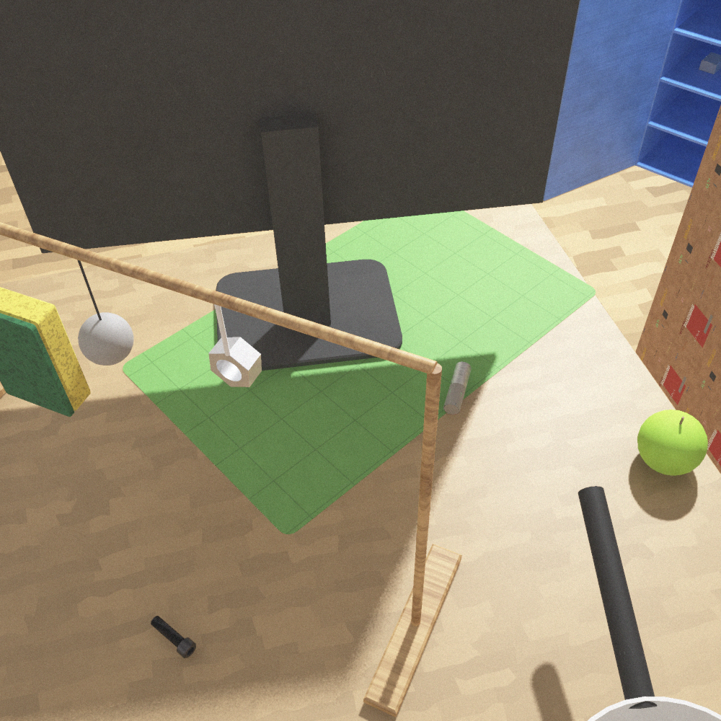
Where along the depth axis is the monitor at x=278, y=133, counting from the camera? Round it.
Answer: approx. 77cm
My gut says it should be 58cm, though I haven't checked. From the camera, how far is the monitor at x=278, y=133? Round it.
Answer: approx. 77cm
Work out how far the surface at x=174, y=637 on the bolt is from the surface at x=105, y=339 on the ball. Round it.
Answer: approx. 29cm
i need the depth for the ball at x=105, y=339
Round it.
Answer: approx. 58cm
